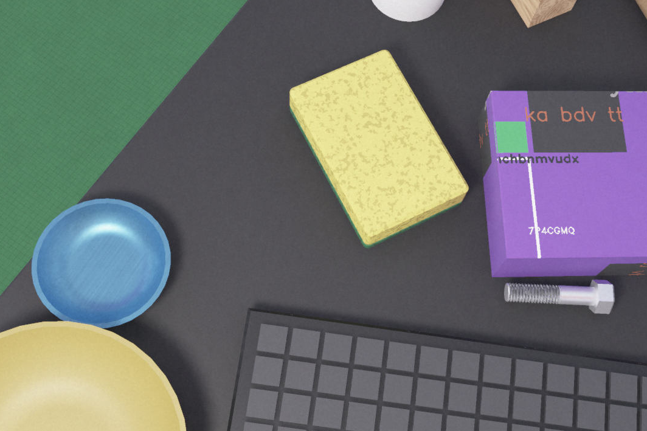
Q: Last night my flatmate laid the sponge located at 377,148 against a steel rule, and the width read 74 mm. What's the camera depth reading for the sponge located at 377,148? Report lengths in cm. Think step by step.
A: Actual span ~ 7.4 cm (from the question)
Edges: (324, 174), (428, 118)
Apparent span = sqrt((428 - 324)**2 + (174 - 118)**2) = 118 px
Focal length ~ 880 px
Depth = focal length * actual span / apparent span = 880 * 7.4 / 118 = 55.2 cm
